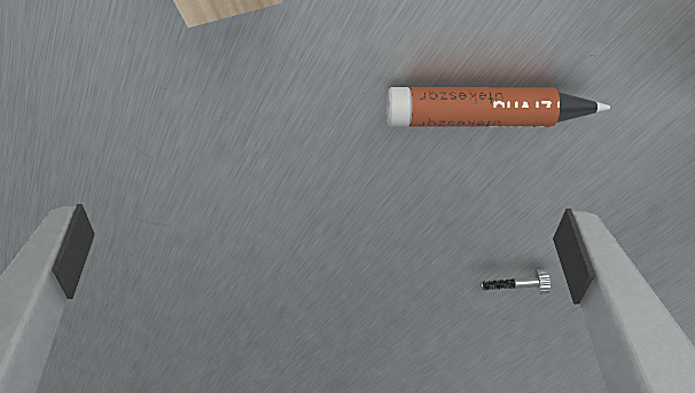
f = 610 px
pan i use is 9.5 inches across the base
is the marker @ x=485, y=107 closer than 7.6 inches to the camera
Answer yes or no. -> No
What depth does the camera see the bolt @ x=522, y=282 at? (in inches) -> 14.4
